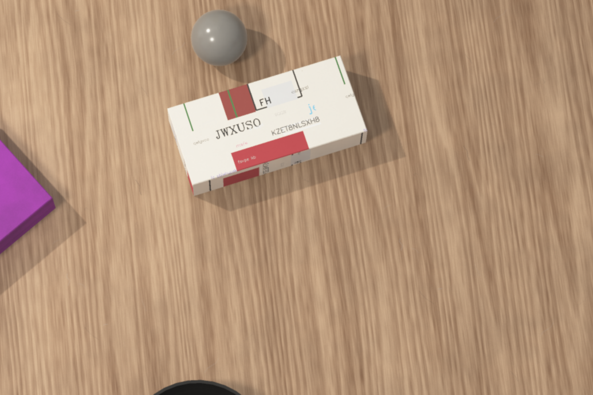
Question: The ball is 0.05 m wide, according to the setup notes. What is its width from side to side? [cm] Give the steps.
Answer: Physical size = 5.0 cm (your figure)
There's nothing to calculate: the width is 5.0 cm.
